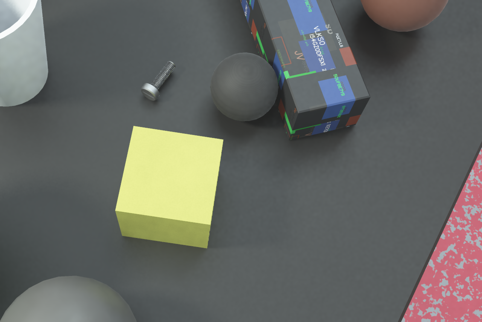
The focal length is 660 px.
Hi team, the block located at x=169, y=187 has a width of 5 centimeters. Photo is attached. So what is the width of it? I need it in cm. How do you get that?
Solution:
Real size = 5.0 cm (from the question)
There's nothing to calculate: the width is 5.0 cm.
